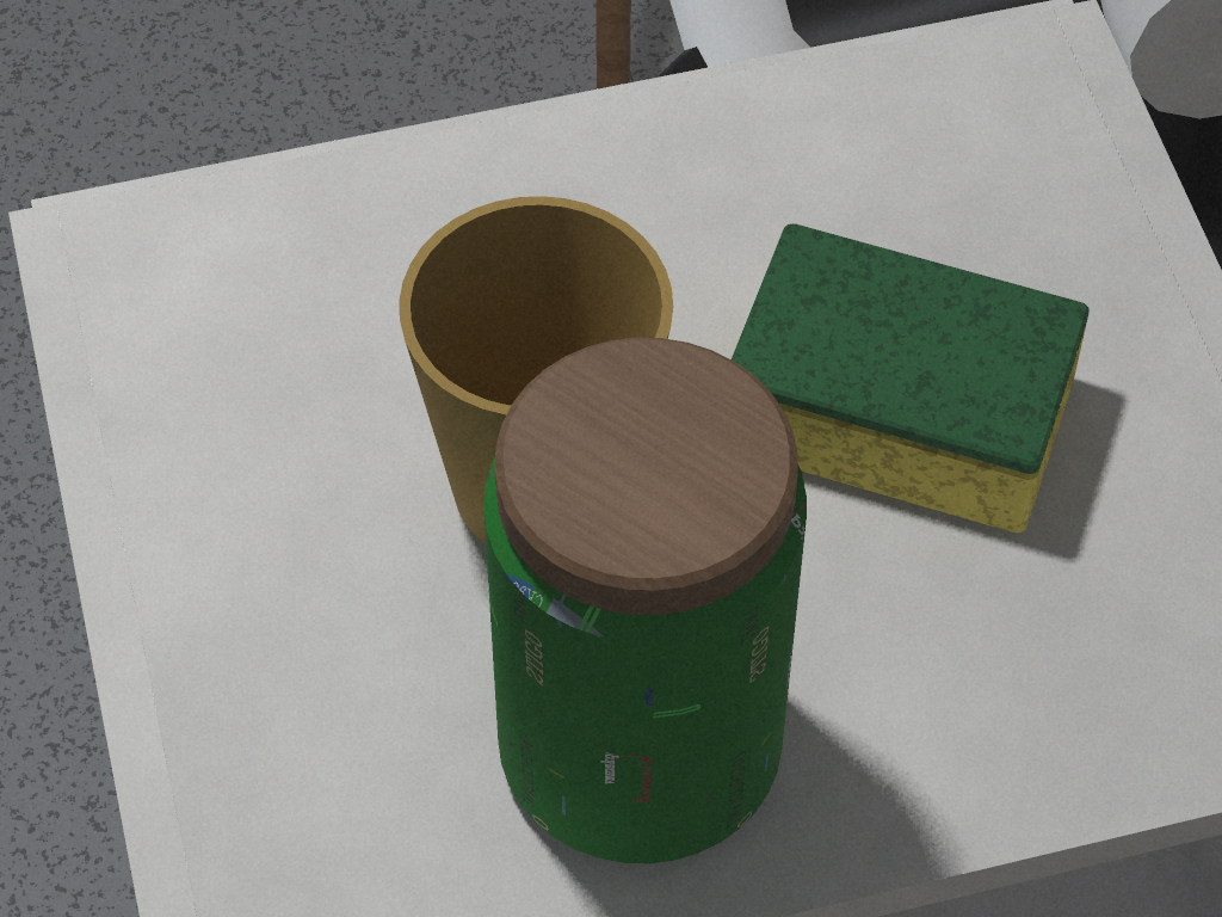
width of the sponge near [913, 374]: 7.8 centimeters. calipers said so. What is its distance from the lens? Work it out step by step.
Physical span ≈ 7.8 cm (as stated)
Opposite edges: (743, 329), (1060, 421)
Apparent span = √((1060 - 743)² + (421 - 329)²) = 330 px
Focal length ≈ 2990 px
Distance from the camera = focal length · physical span / apparent span = 2990 · 7.8 / 330 = 70.7 cm
